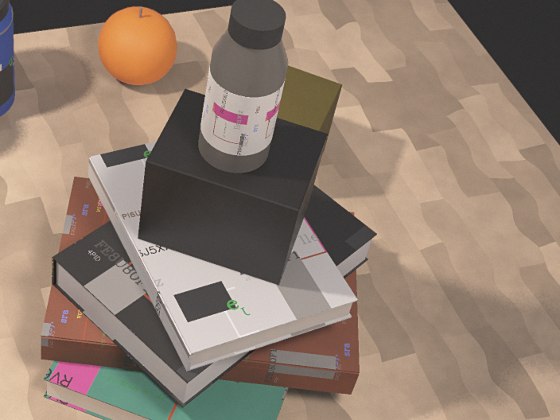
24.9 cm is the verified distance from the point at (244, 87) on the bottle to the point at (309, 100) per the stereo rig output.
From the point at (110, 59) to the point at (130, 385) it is 30.9 cm.
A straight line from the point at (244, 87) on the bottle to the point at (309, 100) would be 24.9 cm long.
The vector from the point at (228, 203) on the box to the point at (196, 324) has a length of 7.7 cm.
